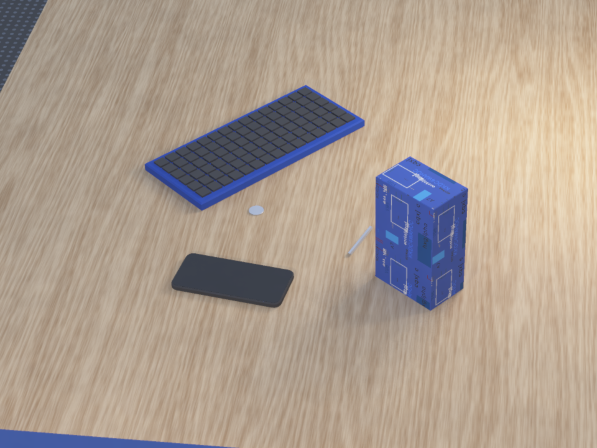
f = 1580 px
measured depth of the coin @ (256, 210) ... 2.15 meters
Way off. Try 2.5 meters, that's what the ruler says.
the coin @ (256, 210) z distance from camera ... 2.5 meters
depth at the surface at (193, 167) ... 2.57 meters
